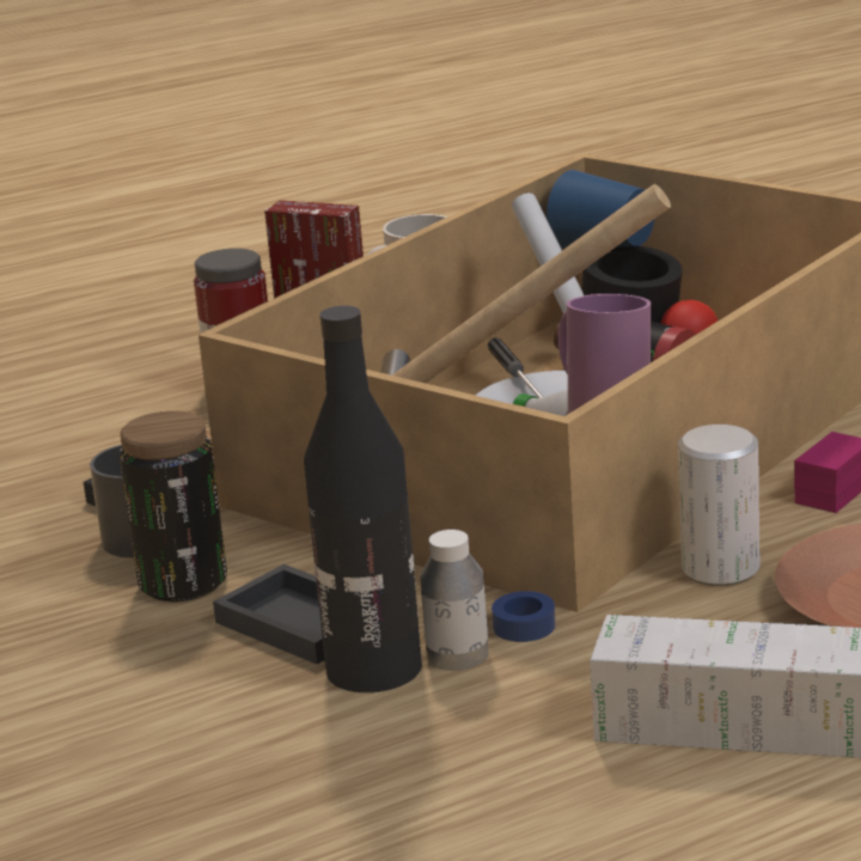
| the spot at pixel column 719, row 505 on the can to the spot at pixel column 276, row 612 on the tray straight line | 38cm |
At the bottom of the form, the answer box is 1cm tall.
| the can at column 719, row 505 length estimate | 13cm |
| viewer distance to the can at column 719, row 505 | 181cm |
